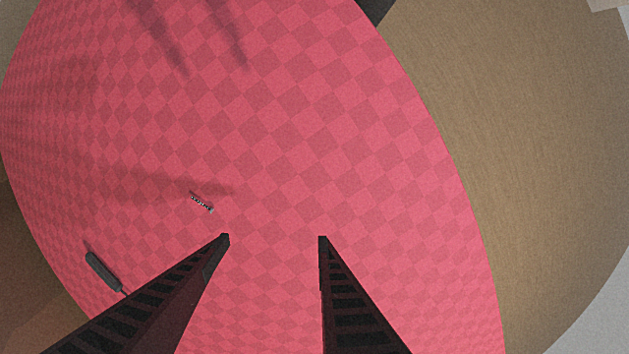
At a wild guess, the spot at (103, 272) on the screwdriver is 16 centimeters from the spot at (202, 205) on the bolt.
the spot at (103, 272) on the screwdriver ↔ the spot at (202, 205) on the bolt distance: 21.6 centimeters
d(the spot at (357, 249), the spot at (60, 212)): 43.8 centimeters
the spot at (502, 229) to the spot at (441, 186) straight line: 147.4 centimeters
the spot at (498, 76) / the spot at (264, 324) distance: 148.5 centimeters
